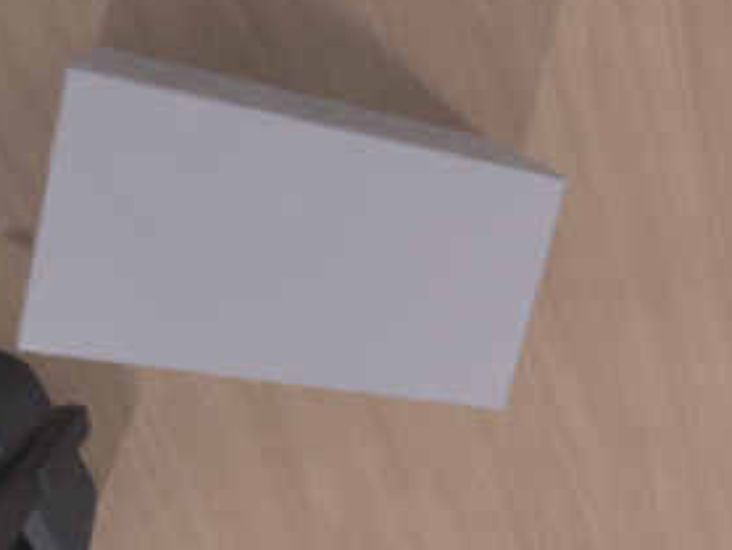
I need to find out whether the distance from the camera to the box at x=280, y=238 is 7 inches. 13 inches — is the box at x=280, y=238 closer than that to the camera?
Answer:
yes
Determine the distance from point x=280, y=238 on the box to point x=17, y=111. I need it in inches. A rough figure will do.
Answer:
4
